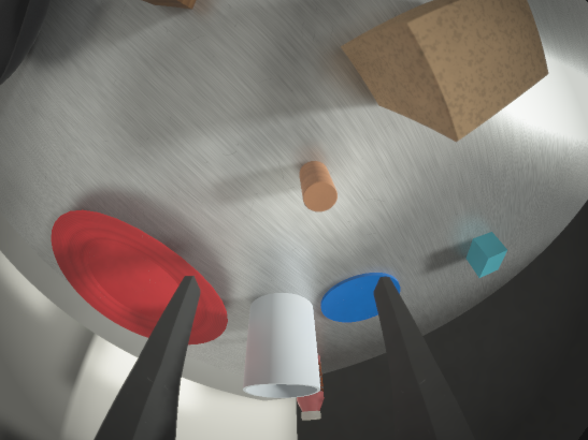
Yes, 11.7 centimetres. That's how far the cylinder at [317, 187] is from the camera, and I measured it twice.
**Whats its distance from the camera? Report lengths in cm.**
The z-distance from the camera to the cylinder at [317, 187] is 11.7 centimetres.

